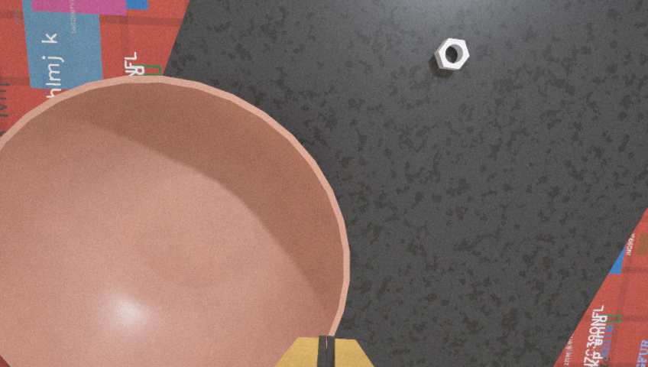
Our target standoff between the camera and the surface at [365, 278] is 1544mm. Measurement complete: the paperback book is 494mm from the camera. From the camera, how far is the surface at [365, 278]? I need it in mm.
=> 263mm
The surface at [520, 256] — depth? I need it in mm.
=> 265mm
